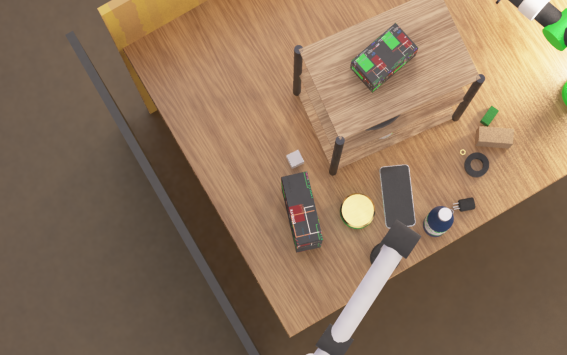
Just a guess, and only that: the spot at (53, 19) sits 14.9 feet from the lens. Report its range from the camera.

15 feet

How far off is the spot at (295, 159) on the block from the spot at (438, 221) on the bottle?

1.3 feet

